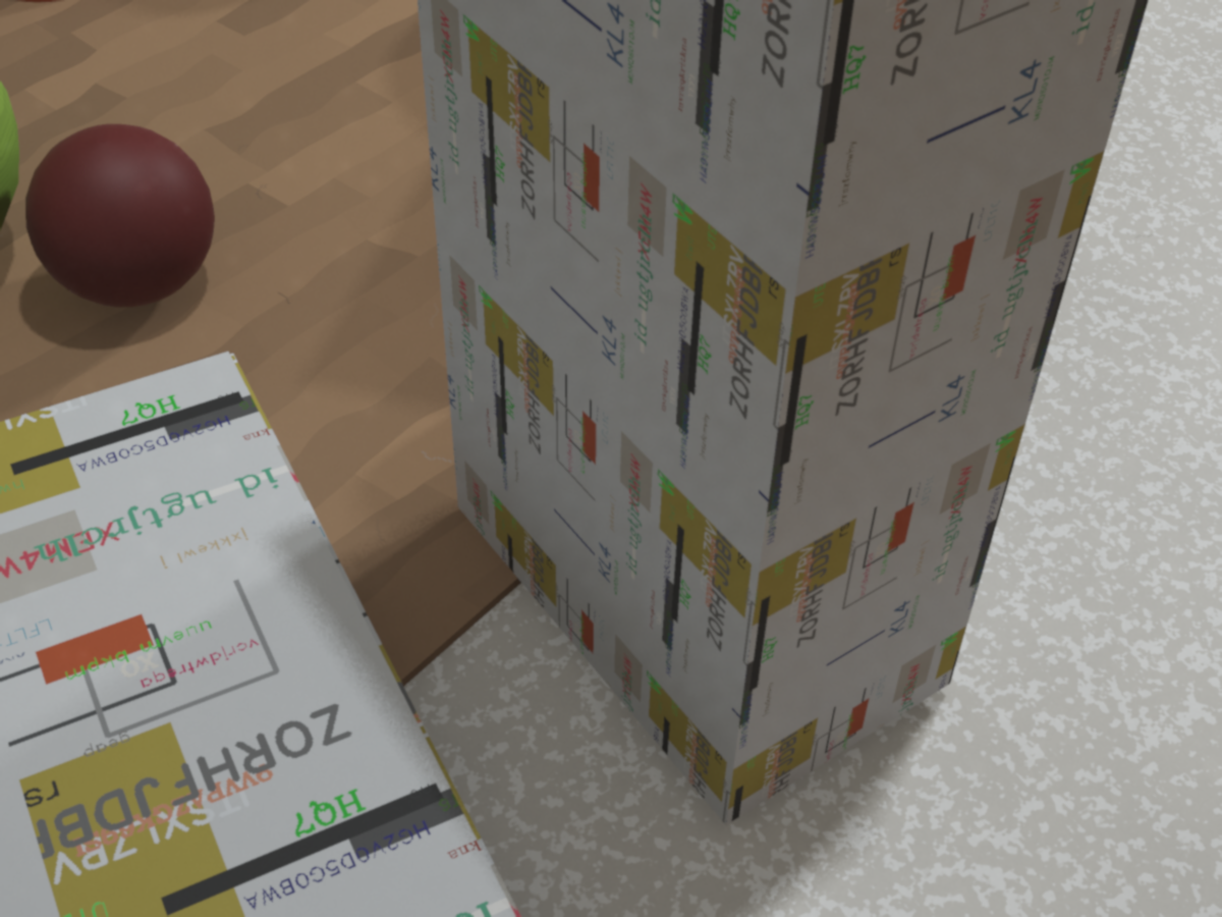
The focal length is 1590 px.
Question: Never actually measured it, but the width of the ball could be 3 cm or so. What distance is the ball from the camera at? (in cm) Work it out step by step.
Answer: Actual size ≈ 4.3 cm
Opposite edges: (52, 148), (185, 281)
Size in pixels = sqrt((185 - 52)^2 + (281 - 148)^2) = 188 px
Depth = focal length * actual size / size in pixels = 1590 * 4.3 / 188 = 36.4 cm
